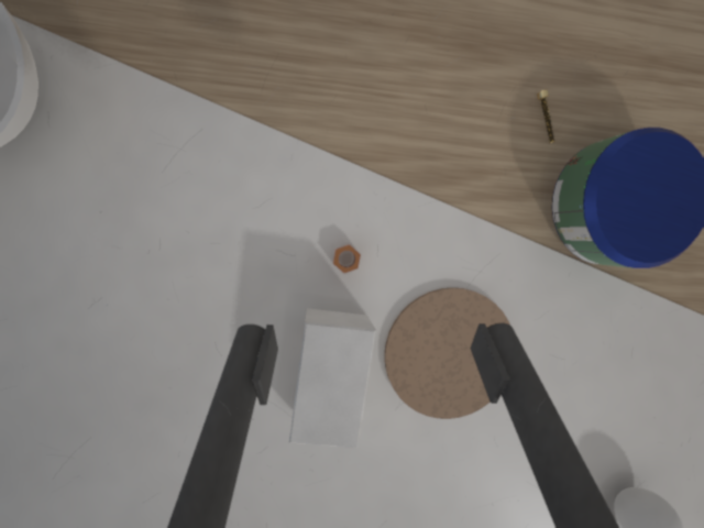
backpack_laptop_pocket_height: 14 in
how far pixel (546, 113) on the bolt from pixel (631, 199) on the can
roughly 2.9 in
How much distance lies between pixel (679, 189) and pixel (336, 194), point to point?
roughly 8.1 in
